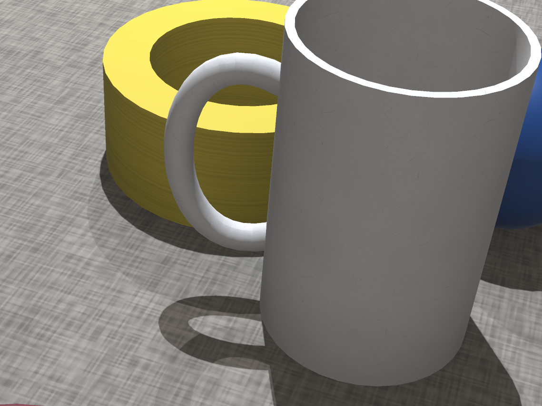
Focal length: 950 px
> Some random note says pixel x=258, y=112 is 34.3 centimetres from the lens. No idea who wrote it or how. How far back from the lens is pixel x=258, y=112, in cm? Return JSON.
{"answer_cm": 36.5}
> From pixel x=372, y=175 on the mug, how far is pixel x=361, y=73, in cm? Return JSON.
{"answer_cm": 7.1}
